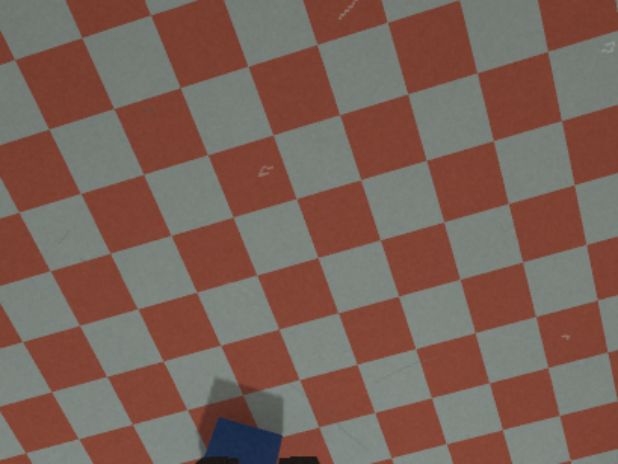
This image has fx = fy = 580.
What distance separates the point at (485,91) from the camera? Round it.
About 18cm.
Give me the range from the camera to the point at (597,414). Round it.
About 22cm.
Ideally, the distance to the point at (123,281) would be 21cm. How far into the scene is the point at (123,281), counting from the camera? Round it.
About 22cm.
